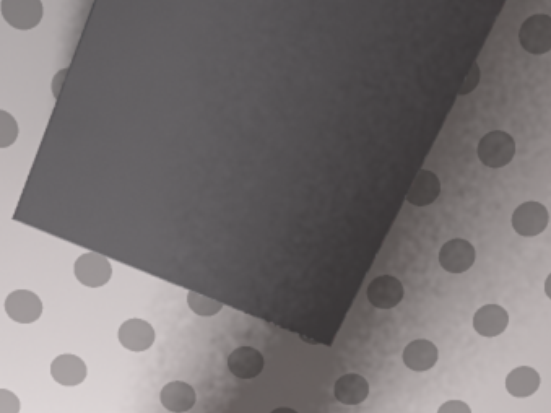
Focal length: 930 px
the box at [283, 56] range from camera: 30.3 centimetres
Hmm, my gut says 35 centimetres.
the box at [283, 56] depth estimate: 30.3 centimetres
